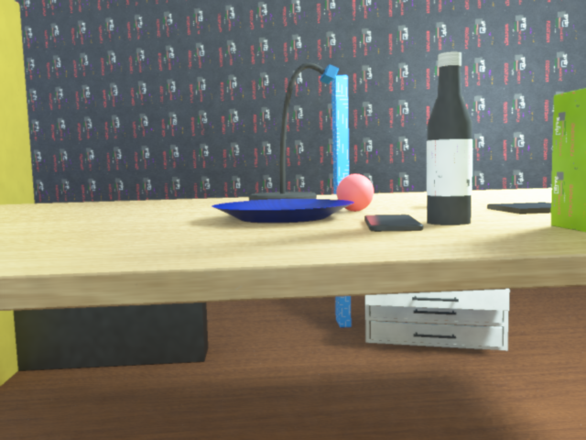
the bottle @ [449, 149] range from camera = 714 millimetres
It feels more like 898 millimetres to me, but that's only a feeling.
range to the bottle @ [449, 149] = 714 millimetres
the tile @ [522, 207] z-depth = 858 millimetres
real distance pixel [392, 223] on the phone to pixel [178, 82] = 4002 millimetres
